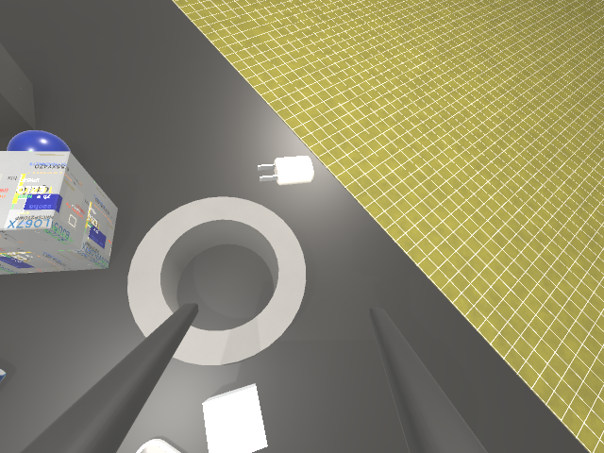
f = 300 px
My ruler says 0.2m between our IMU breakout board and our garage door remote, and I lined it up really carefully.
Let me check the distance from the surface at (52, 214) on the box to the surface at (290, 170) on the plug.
0.174m.

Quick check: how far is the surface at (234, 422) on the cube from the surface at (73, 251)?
0.15m.

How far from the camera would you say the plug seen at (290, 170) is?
0.274m.

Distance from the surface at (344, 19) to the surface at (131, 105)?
1.608m.

